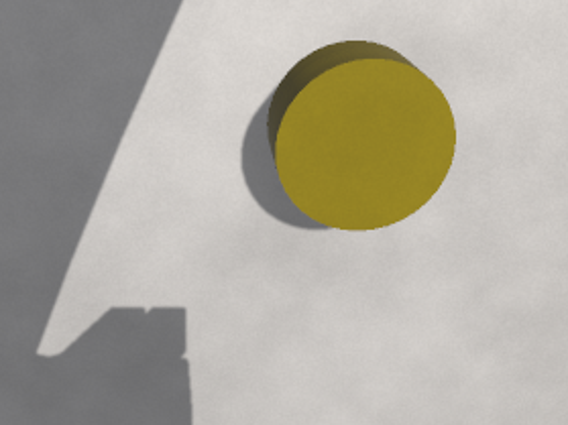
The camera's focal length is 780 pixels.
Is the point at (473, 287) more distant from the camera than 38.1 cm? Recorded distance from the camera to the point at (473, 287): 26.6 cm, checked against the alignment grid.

no

